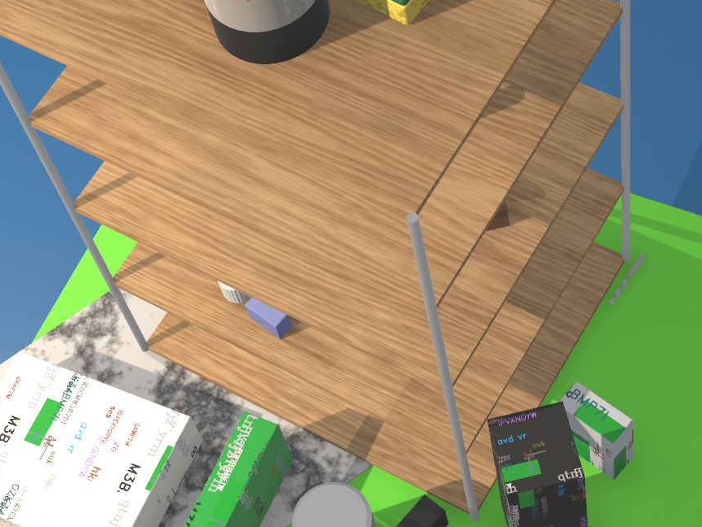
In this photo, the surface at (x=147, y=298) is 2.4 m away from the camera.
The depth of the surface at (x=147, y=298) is 2.4 m.
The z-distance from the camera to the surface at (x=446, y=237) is 1.93 m.
